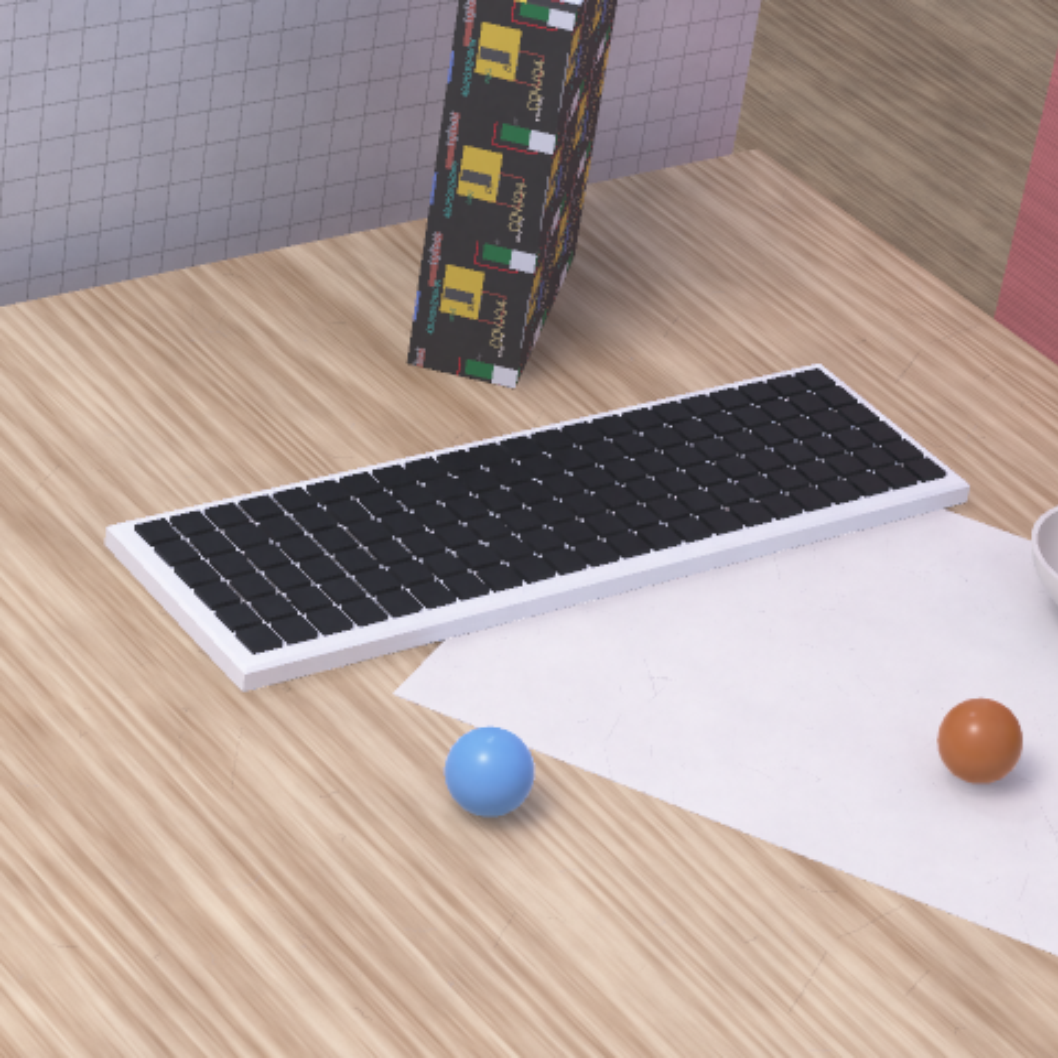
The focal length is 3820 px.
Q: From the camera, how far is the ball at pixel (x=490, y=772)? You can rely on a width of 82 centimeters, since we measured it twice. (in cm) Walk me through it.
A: 82 centimeters can't be right, so I'll go by the picture.
Actual span: about 3.9 cm
Endpoints: (446, 772), (534, 772)
Apparent span = 534 - 446 = 88 px
Distance from the camera = focal length * actual span / apparent span = 3820 * 3.9 / 88 = 169.3 cm
